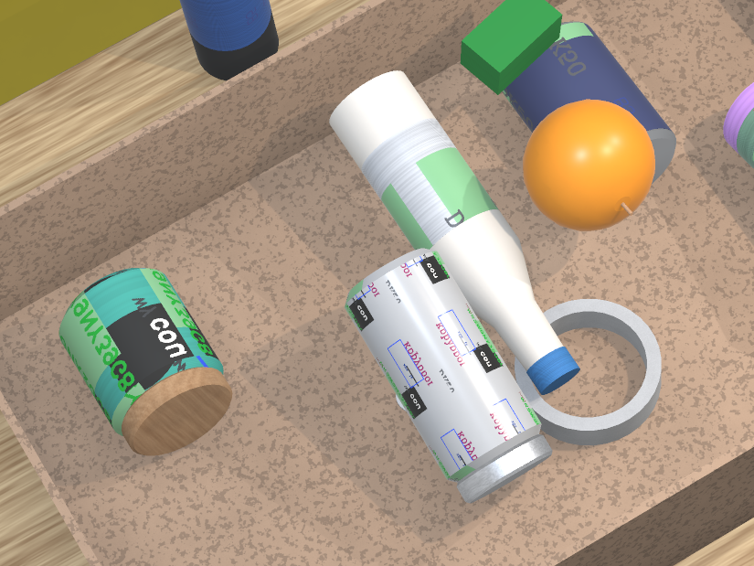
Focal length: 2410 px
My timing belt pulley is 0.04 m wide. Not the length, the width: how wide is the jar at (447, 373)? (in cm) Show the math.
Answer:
Depth: about 151.2 cm
Endpoints: (400, 401), (493, 345)
Size in pixels = sqrt((493 - 400)^2 + (401 - 345)^2) = 109 px
Real size = depth * size in pixels / focal length = 151.2 * 109 / 2410 = 6.8 cm
